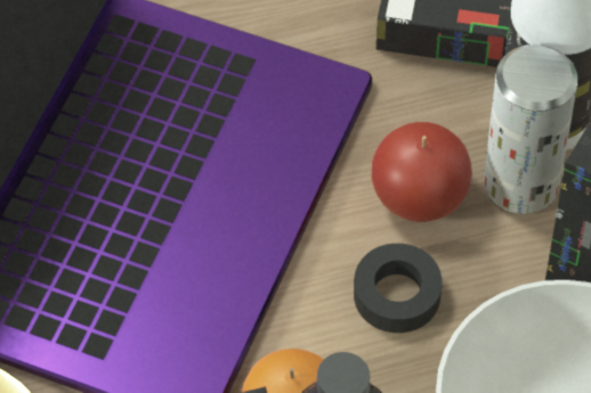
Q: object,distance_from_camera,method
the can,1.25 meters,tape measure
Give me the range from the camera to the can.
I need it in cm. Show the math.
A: Distance from the camera: about 125.0 cm, as given
No estimate is needed, so the answer is 125.0 cm.
